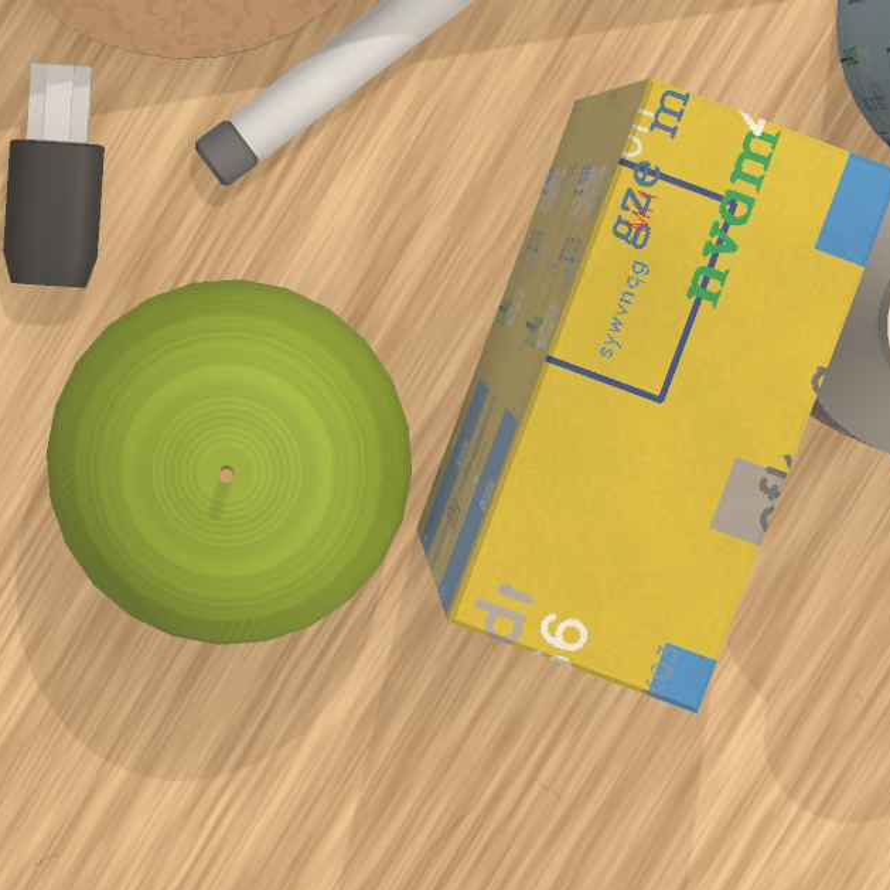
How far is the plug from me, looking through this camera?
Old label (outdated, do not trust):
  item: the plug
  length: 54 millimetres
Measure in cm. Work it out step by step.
True size ≈ 4.3 cm
Edge pixels: (48, 285), (62, 64)
Apparent size = √((62 − 48)² + (285 − 64)²) = 221 px
Focal length ≈ 4500 px
Distance = focal length × true size ÷ apparent size = 4500 × 4.3 ÷ 221 = 87.6 cm
